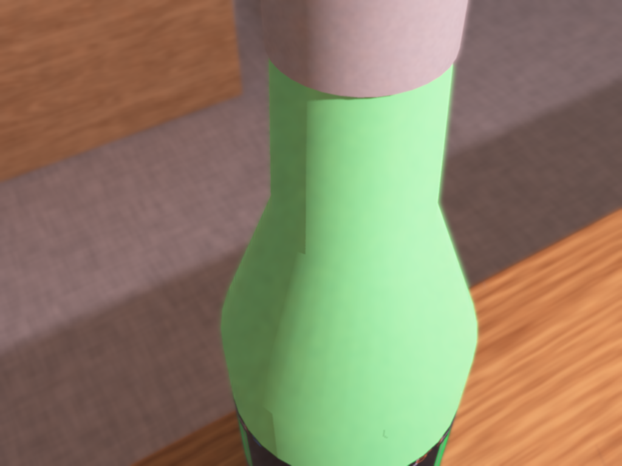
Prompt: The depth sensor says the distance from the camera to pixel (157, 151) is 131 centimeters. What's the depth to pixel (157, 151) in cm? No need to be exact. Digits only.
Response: 131

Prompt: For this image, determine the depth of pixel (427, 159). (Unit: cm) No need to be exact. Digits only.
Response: 11

